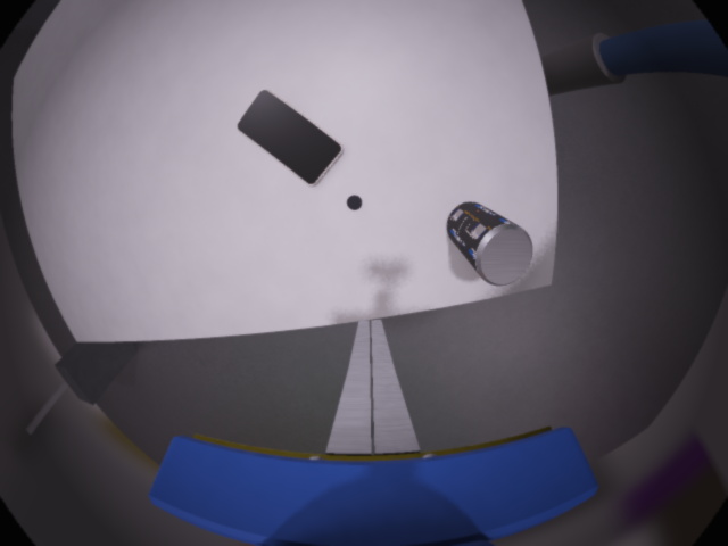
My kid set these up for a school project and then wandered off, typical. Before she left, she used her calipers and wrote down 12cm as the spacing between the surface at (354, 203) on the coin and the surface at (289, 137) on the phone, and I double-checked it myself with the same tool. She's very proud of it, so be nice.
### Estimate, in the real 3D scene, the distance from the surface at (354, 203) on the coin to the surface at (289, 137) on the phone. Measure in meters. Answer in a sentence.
As the crow flies, the surface at (354, 203) on the coin to the surface at (289, 137) on the phone is 0.12 meters.

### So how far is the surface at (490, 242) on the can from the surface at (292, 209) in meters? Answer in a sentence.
In the real scene, the surface at (490, 242) on the can and the surface at (292, 209) are separated by 0.249 meters, point to point.

